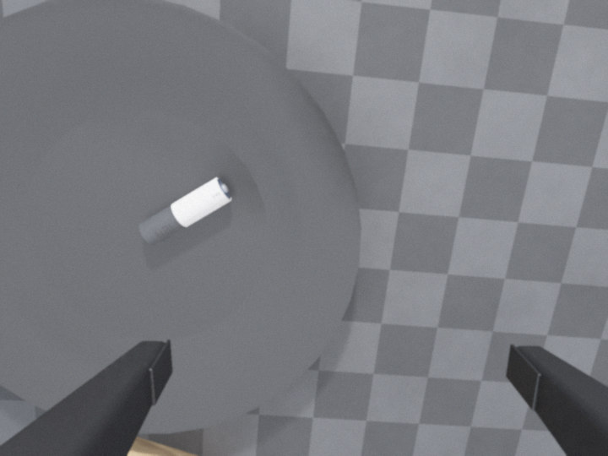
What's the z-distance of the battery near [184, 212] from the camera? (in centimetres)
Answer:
In camera coordinates, the battery near [184, 212] has a depth of 22.2cm.
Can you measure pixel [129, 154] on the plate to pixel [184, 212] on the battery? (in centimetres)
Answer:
Going straight from pixel [129, 154] on the plate to pixel [184, 212] on the battery covers 4.5cm.
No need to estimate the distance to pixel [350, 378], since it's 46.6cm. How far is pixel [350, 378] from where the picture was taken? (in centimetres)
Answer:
The depth of pixel [350, 378] is 46.6cm.
